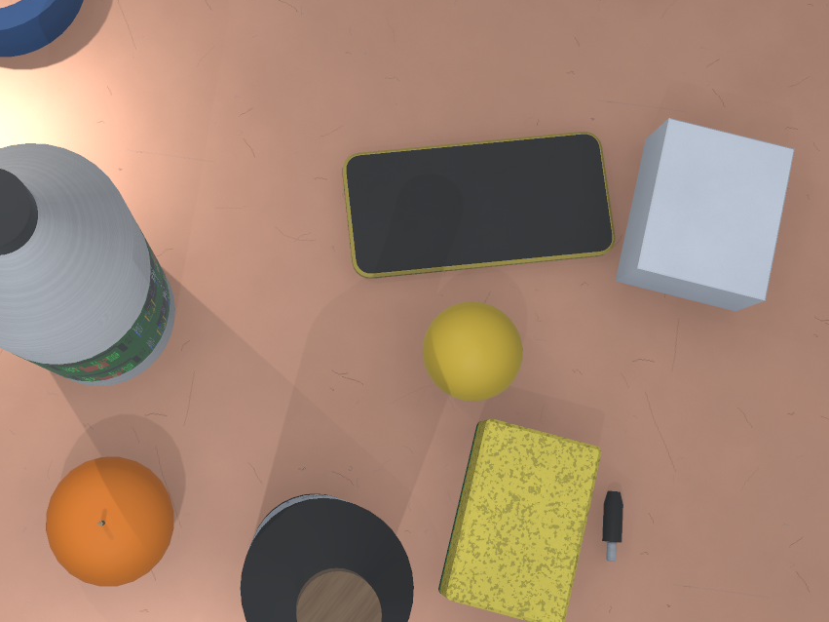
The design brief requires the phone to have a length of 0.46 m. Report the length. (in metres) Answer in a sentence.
My estimate is 0.157 m.
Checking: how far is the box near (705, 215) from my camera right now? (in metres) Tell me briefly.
Around 0.748 m.
